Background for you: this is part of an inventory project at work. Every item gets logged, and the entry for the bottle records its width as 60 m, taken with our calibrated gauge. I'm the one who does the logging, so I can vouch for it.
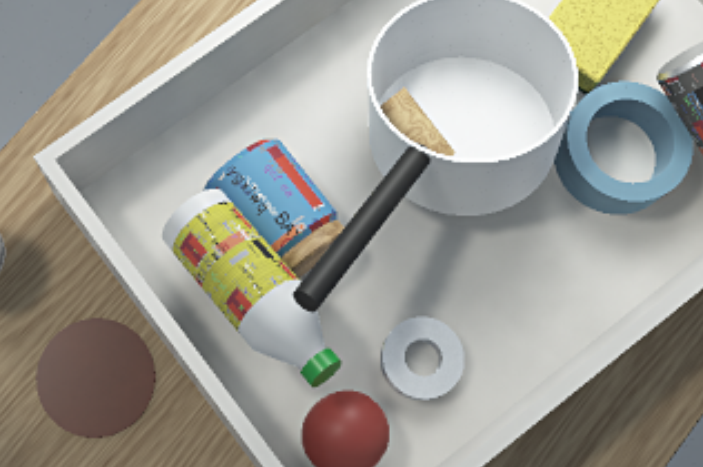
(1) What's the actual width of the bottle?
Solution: 60 m can't be right. It looks like about 60 mm.
